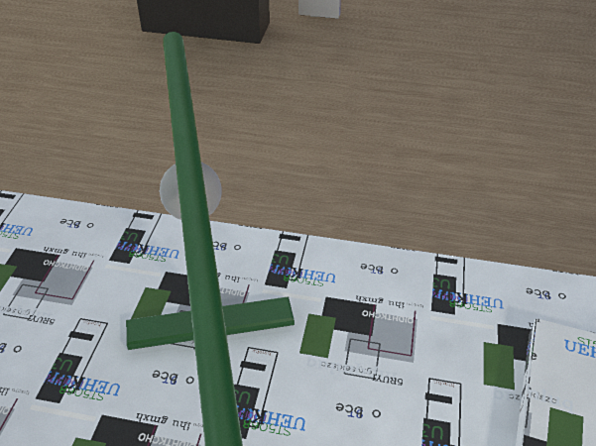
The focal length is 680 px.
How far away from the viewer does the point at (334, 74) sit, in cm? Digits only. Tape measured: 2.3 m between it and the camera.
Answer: 230
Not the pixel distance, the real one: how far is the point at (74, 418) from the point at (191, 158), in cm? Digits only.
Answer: 35
